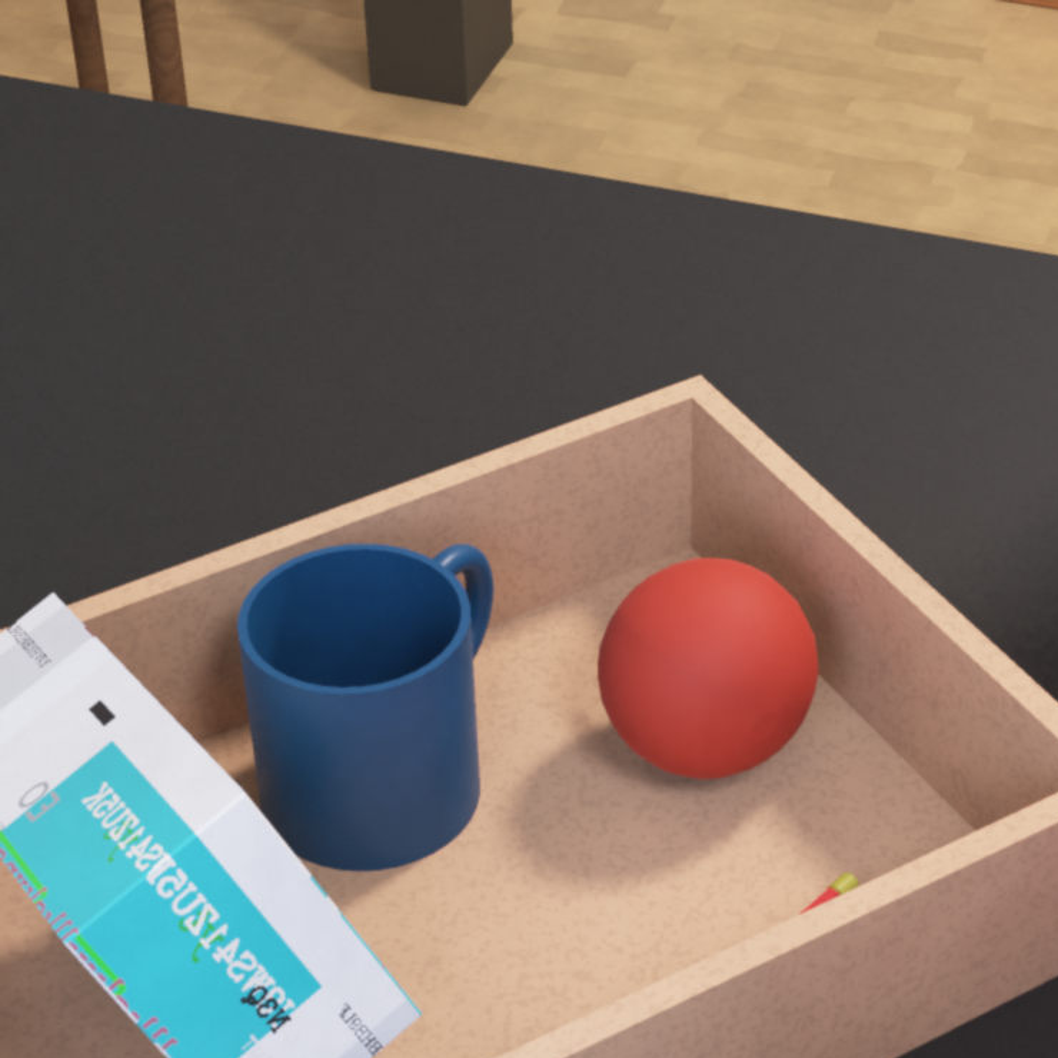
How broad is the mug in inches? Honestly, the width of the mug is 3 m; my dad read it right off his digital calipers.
That 3 m doesn't fit this picture. I'd estimate 3 in.
